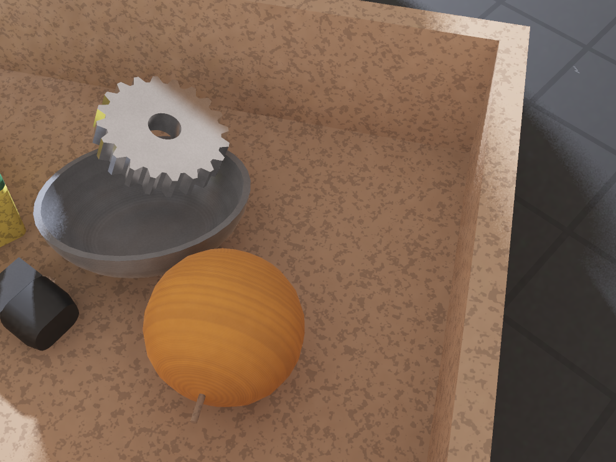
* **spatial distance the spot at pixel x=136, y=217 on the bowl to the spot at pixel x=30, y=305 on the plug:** 63 mm.
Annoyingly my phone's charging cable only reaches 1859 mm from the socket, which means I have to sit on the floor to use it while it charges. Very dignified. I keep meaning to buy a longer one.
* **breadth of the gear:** 56 mm.
